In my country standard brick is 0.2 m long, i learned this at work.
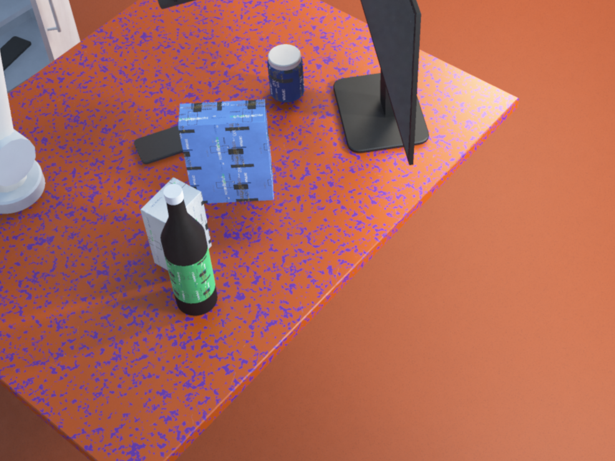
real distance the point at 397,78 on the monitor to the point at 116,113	0.7 m
